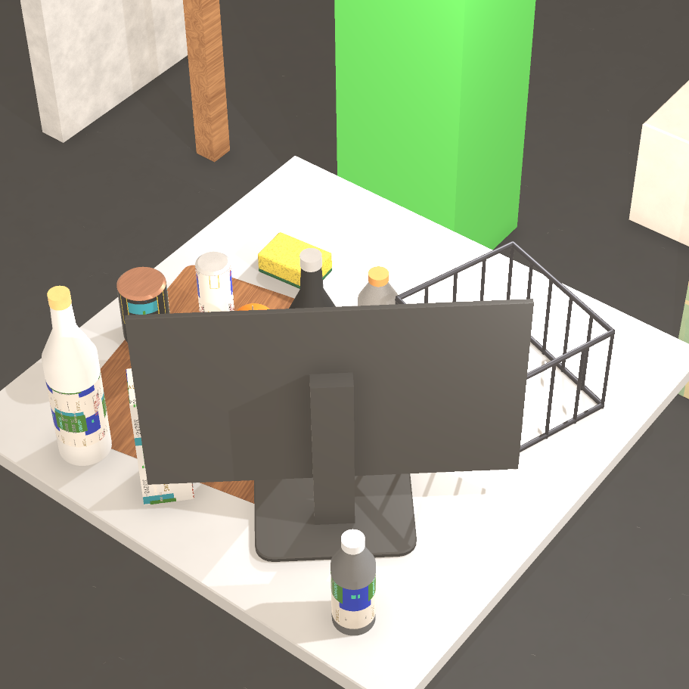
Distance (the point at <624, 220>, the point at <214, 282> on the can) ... 171 centimetres
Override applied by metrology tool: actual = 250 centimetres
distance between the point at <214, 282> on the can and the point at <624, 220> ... 250 centimetres
